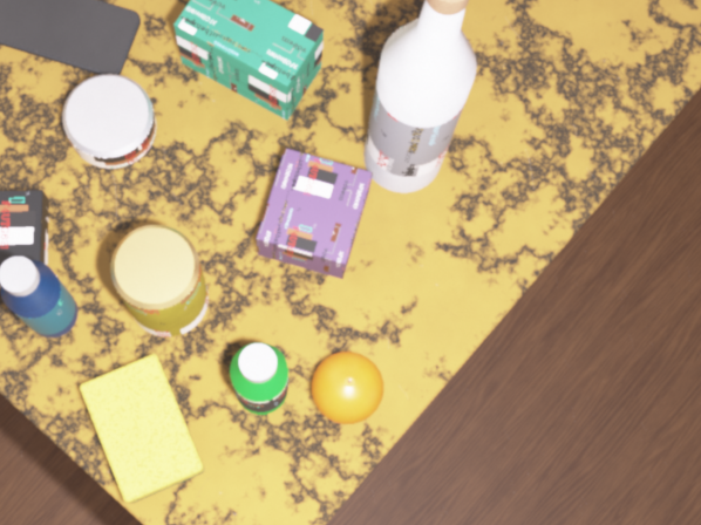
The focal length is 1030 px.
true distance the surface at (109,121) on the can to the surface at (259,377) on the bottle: 12.2 inches
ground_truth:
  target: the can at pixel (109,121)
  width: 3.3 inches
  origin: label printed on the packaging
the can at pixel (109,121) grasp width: 3.3 inches
